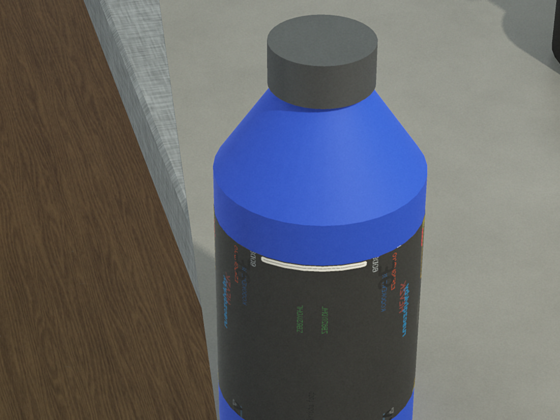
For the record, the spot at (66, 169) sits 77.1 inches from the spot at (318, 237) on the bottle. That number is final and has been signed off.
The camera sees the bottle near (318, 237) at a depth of 17.3 inches.
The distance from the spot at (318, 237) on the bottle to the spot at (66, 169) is 77.1 inches.
